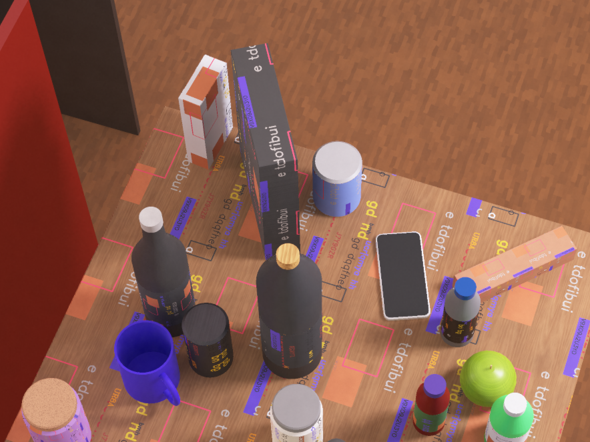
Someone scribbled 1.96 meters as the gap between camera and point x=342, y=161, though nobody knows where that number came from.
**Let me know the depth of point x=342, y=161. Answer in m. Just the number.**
2.21

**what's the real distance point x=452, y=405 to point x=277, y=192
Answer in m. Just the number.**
0.4

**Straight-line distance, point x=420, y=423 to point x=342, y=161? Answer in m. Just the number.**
0.41

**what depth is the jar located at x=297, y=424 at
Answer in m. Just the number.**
1.98

